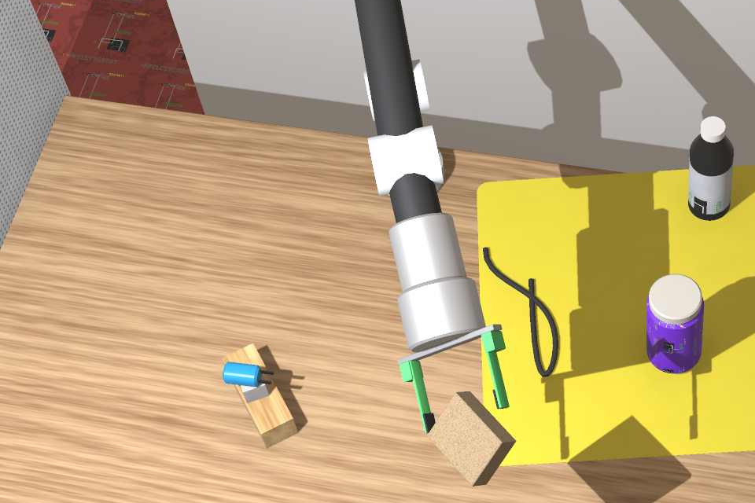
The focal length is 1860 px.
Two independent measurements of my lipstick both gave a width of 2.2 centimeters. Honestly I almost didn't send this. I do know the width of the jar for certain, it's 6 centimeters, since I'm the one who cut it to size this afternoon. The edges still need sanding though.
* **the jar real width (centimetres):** 6
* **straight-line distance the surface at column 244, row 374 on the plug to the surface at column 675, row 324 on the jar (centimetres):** 47
